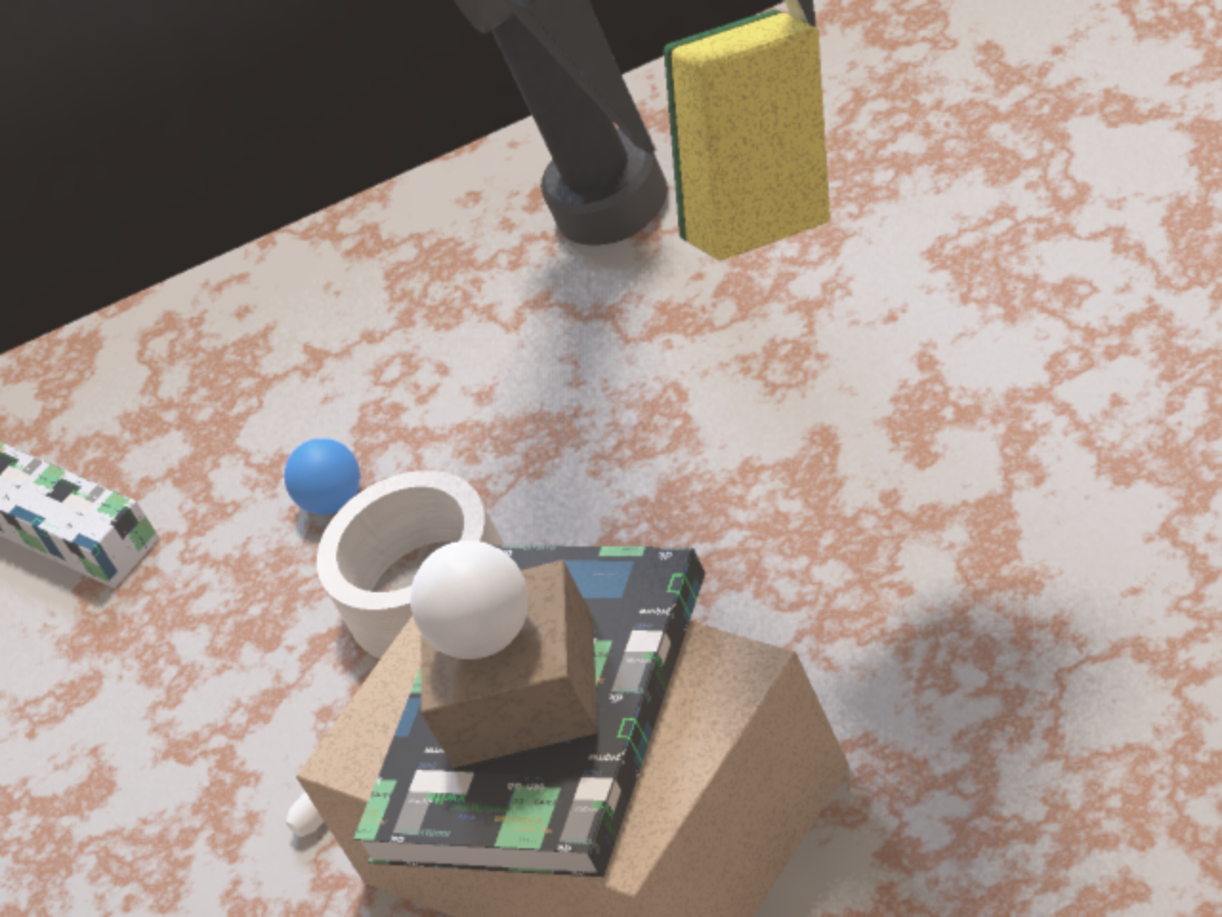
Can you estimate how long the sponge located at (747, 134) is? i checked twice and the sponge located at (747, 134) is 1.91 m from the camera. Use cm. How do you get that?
Depth = 191.0 cm (given)
Endpoints: (739, 22), (758, 247)
Span in pixels = √((758 − 739)² + (247 − 22)²) = 226 px
Focal length ≈ 3630 px
Physical span = depth × span in pixels ÷ focal length = 191.0 × 226 ÷ 3630 = 11.9 cm
